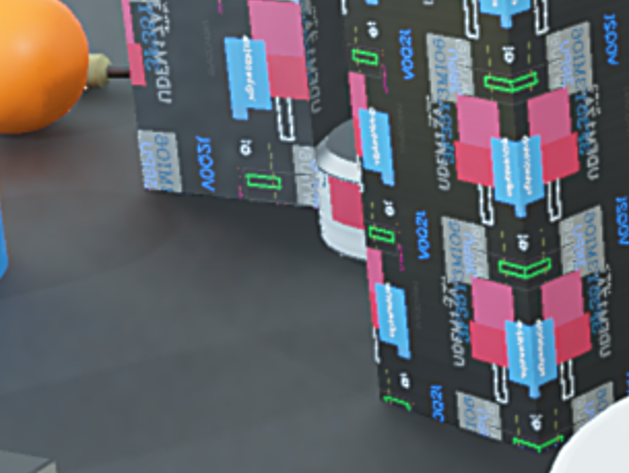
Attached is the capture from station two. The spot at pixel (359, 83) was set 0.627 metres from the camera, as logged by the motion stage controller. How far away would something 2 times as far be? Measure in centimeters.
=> 125.4
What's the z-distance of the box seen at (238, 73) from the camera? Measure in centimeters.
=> 80.7
